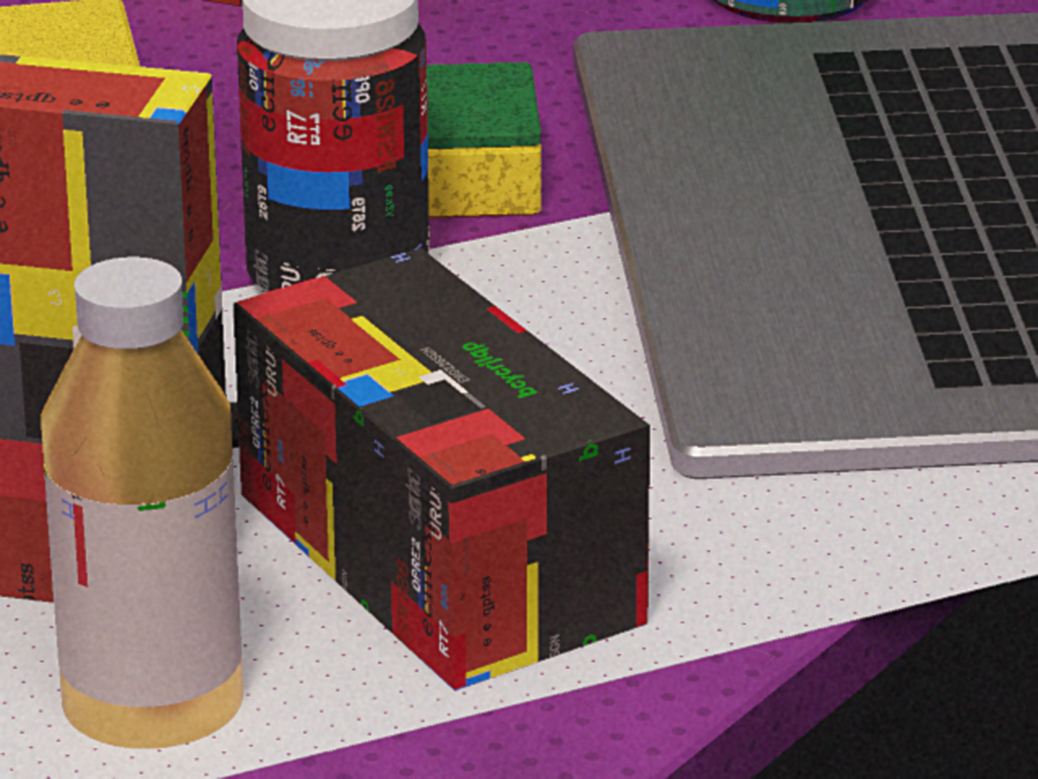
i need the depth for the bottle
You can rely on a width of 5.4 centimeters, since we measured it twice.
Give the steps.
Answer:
Physical span = 5.4 cm (from the question)
Edge pixels: (47, 509), (234, 497)
Apparent span = sqrt((234 - 47)**2 + (509 - 497)**2) = 187 px
Focal length ~ 4050 px
Distance = focal length * physical span / apparent span = 4050 * 5.4 / 187 = 117.0 cm
